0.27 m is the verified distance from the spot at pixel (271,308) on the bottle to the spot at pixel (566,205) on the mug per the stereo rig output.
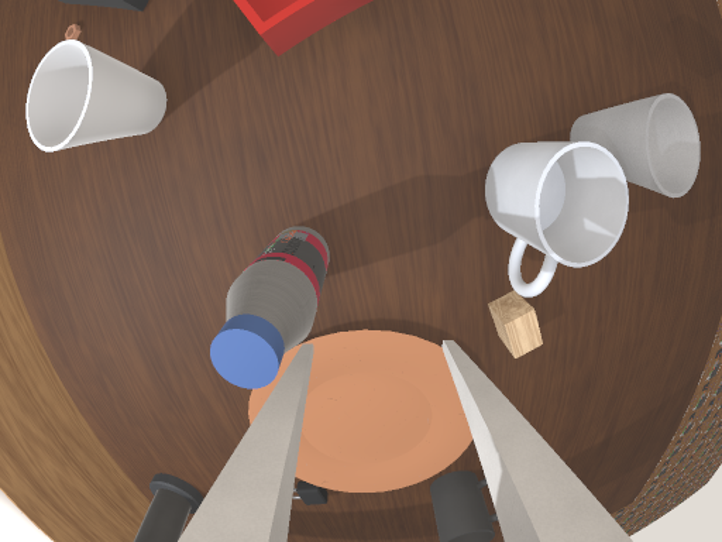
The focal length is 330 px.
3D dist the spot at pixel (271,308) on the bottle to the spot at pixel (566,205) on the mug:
0.27 m
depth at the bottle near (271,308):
0.155 m
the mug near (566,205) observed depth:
0.264 m
